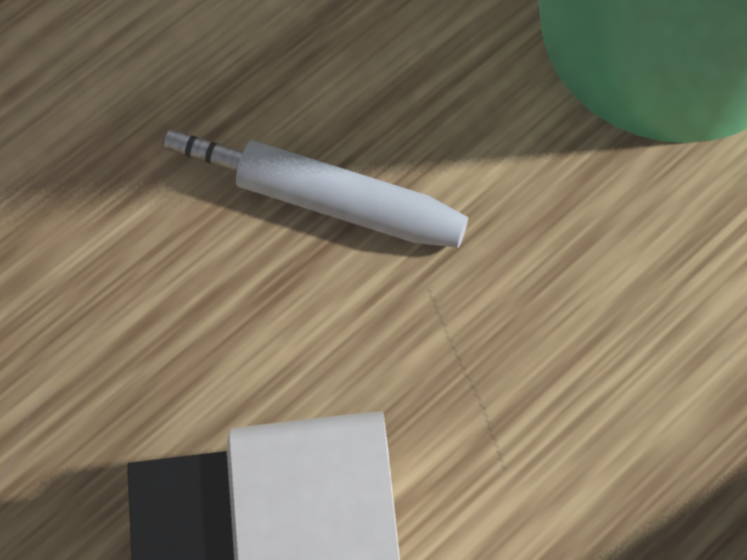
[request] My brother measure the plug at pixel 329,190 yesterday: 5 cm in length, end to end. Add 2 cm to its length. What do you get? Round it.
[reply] 7 cm
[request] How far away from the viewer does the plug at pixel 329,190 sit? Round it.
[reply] 25 cm
